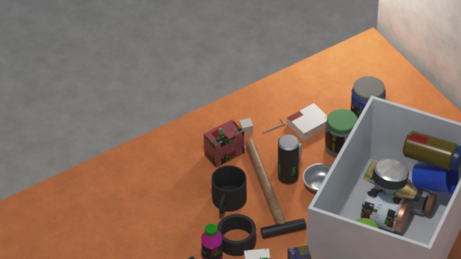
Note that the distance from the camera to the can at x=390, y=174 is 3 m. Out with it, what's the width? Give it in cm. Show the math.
Distance ≈ 300.0 cm (as stated)
Opposite edges: (373, 170), (407, 178)
Apparent span = √((407 - 373)² + (178 - 170)²) = 35 px
Focal length ≈ 1540 px
Actual span = distance · apparent span / focal length = 300.0 · 35 / 1540 = 6.8 cm
